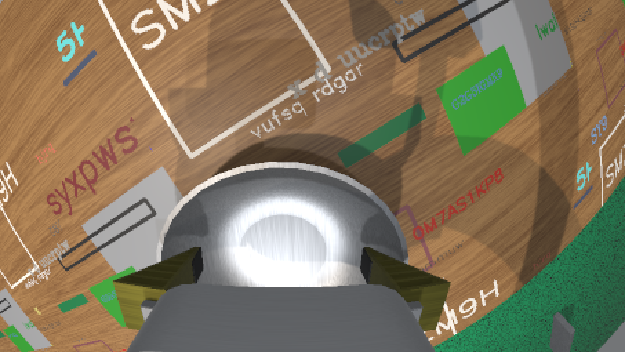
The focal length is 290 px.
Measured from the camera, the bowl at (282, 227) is 189 mm away.
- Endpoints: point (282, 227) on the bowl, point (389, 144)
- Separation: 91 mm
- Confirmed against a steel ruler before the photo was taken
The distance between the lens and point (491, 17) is 168 mm.
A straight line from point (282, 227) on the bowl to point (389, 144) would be 91 mm long.
